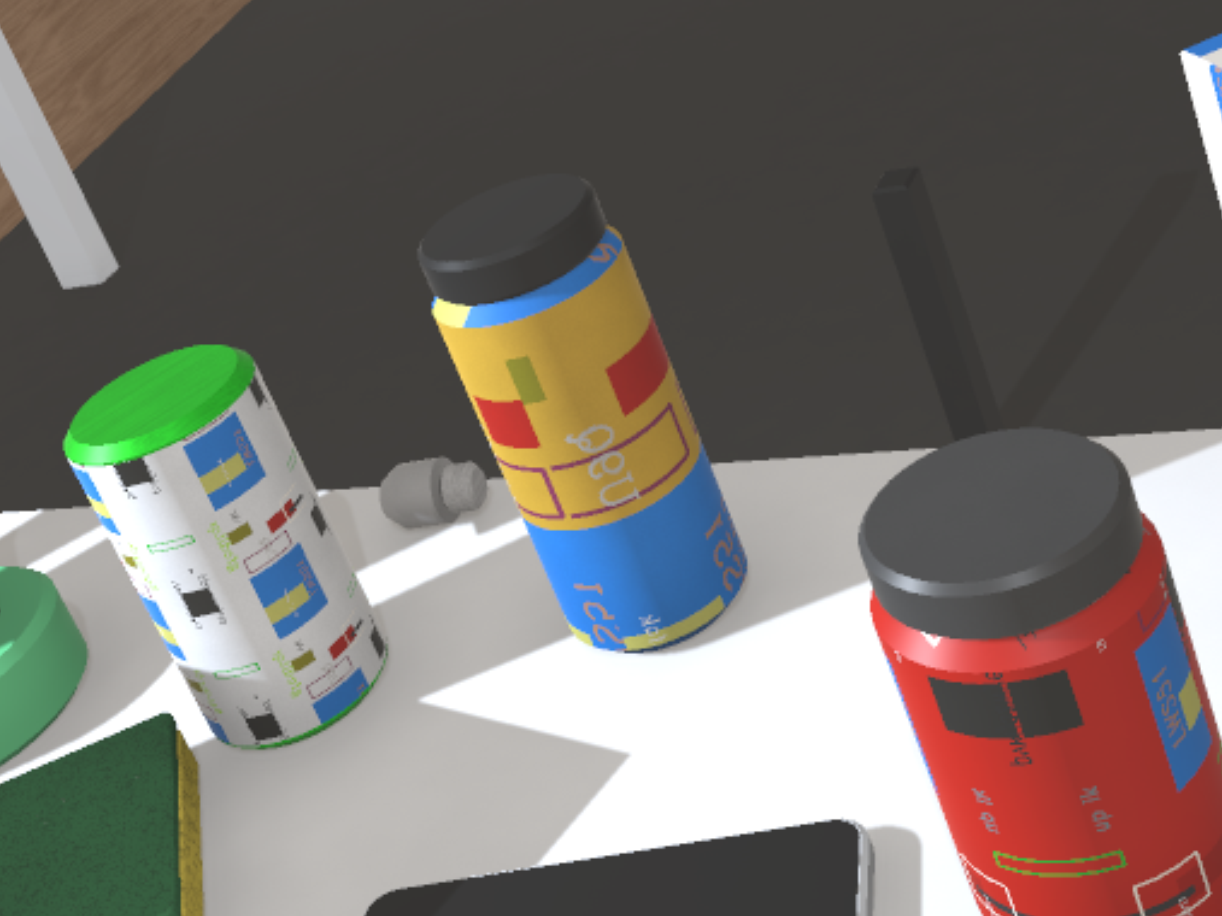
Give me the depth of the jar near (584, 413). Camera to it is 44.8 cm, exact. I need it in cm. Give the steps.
Depth = 44.8 cm (from the question)
So the depth is 44.8 cm.
